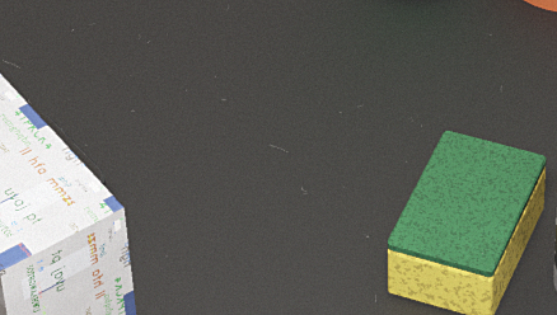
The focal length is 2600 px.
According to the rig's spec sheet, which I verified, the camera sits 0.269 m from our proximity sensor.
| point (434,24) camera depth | 1.468 m |
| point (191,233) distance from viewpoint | 1.362 m |
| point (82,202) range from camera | 1.095 m |
